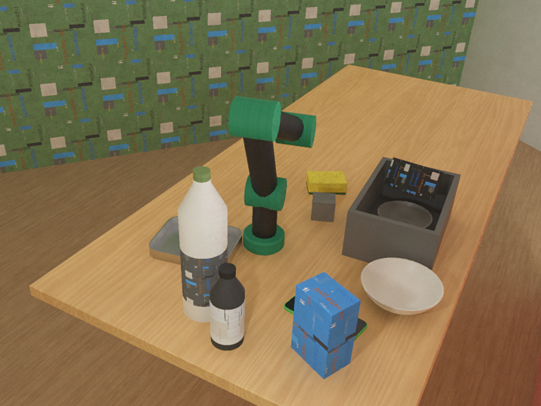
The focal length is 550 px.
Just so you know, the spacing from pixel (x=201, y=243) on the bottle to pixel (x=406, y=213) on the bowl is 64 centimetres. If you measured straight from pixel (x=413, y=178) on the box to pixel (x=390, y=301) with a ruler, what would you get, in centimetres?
30.9 centimetres.
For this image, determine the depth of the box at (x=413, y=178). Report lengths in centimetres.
128.3 centimetres.
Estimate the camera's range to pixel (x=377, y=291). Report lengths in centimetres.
116 centimetres.
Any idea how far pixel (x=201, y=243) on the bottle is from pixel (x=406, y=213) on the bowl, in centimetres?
64 centimetres.
